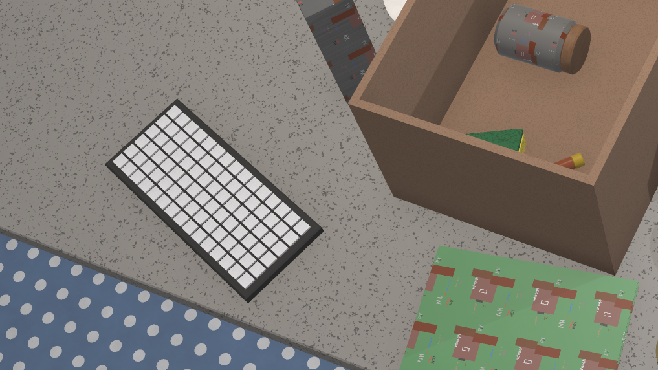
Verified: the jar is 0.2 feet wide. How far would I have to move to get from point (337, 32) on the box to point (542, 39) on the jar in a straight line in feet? about 0.8 feet
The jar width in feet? 0.2 feet
